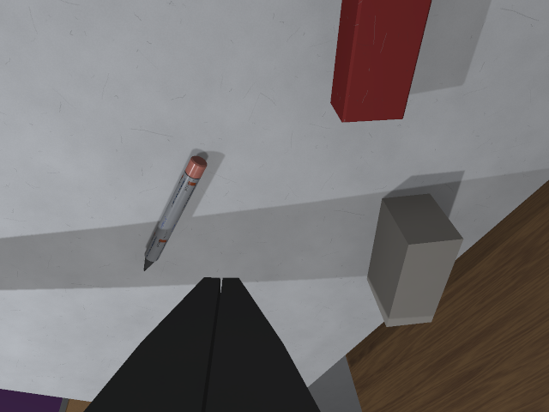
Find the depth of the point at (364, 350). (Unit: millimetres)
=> 789 mm
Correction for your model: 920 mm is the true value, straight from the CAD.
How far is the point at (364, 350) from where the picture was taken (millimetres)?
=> 920 mm
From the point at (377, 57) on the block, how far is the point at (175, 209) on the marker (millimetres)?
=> 207 mm
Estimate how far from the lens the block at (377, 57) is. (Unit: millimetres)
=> 263 mm
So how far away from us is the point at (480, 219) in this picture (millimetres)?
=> 431 mm
